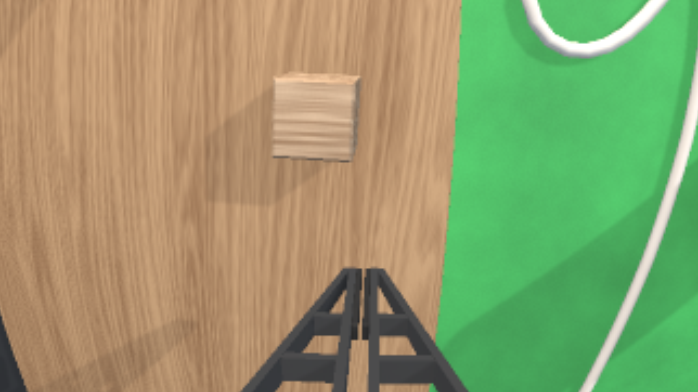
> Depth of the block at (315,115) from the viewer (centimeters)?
16.6 centimetres.
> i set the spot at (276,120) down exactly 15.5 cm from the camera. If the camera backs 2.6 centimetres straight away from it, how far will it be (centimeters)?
18.1 centimetres.
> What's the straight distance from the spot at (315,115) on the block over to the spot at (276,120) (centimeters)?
1.4 centimetres.
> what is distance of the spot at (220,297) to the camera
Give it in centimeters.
21.4 centimetres.
